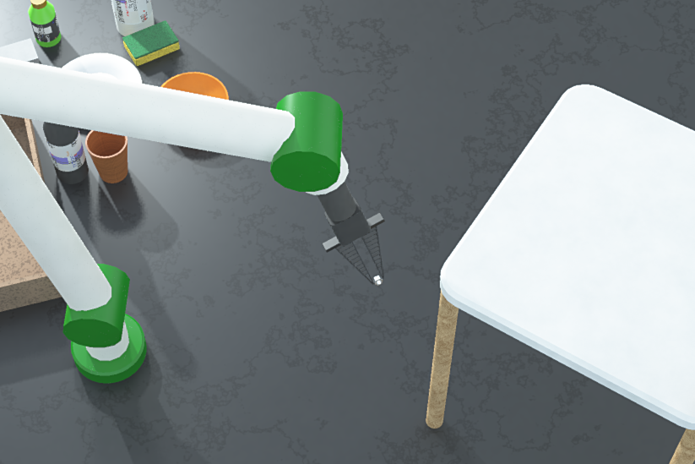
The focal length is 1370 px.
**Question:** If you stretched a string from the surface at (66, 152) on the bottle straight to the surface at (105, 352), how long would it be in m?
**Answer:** 0.4 m

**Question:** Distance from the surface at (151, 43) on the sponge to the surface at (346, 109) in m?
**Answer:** 0.41 m

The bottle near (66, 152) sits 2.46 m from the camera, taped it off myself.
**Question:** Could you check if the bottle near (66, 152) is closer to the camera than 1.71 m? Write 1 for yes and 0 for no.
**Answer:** 0

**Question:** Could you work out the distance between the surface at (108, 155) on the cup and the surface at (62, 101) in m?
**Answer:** 0.8 m

